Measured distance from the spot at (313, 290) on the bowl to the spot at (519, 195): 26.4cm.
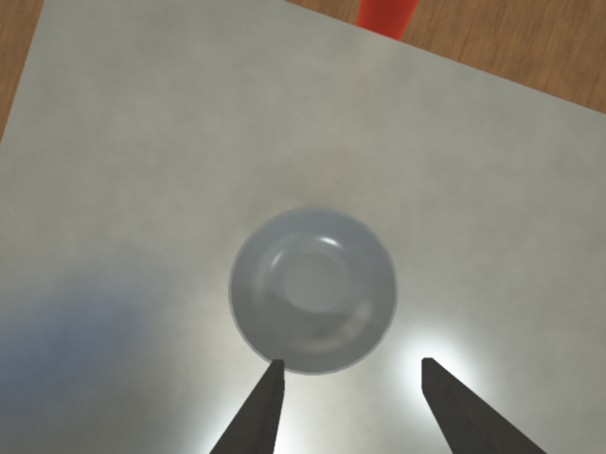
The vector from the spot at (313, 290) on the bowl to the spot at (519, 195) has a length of 26.4cm.
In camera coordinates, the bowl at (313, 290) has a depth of 42.3cm.
